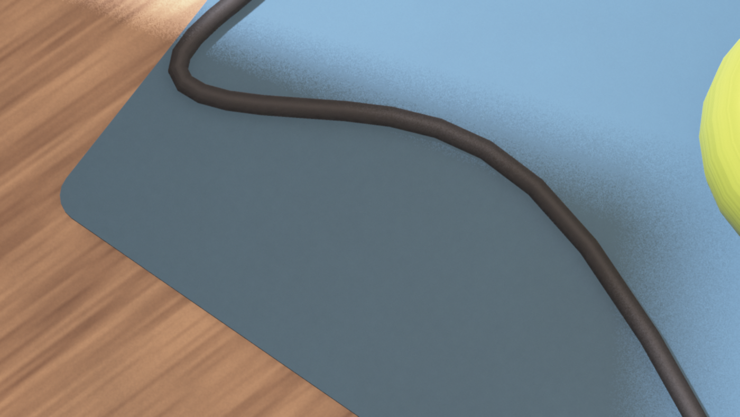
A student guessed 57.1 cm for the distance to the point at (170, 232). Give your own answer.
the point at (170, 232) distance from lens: 54.9 cm
